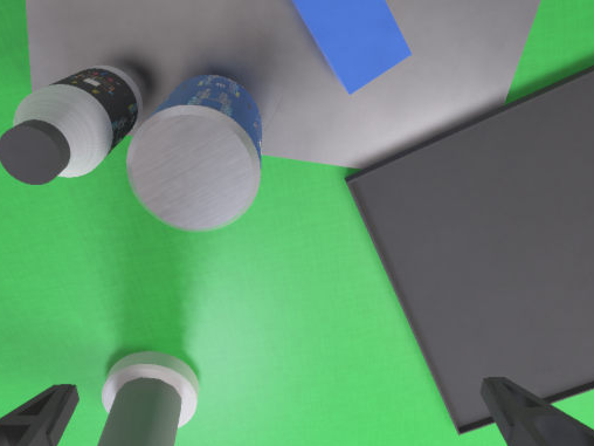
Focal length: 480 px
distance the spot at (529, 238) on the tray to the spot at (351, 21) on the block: 9.7 inches
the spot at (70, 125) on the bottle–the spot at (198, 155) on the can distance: 2.6 inches
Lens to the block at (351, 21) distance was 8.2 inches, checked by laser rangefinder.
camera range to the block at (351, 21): 8.2 inches
